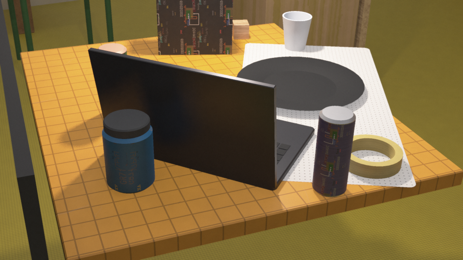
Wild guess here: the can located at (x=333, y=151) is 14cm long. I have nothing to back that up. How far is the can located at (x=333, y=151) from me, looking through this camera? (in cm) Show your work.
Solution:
True size ≈ 14.0 cm
Opposite edges: (328, 197), (338, 106)
Size in the image = sqrt((338 - 328)^2 + (197 - 106)^2) = 92 px
Focal length ≈ 620 px
Distance = focal length * true size / size in the image = 620 * 14.0 / 92 = 94.3 cm
